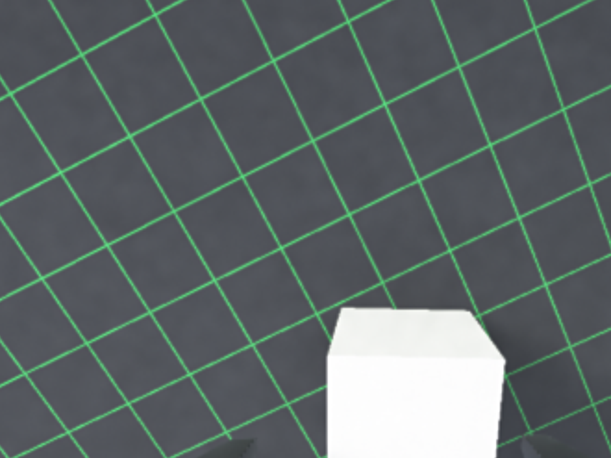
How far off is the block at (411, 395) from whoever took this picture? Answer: That's 4.1 inches.
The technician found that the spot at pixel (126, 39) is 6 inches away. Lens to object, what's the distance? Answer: From what you told me, 6 inches.
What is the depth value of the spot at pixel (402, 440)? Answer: 4.1 inches.
